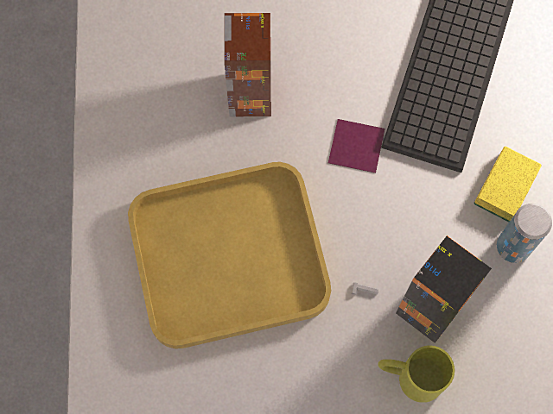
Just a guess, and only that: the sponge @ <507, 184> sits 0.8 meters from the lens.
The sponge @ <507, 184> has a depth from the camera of 1.62 meters.
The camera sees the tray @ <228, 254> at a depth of 1.61 meters.
